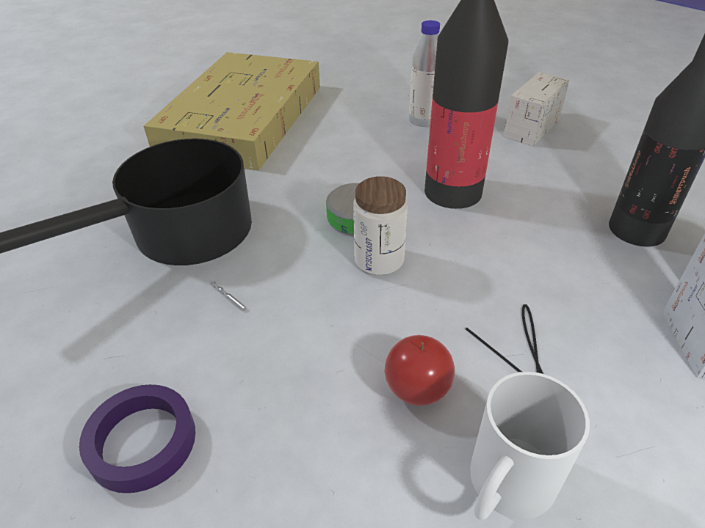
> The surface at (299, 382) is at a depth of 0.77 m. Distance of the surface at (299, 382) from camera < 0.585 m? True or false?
False
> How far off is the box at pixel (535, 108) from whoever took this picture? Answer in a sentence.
The box at pixel (535, 108) sits 1.161 m from the camera.
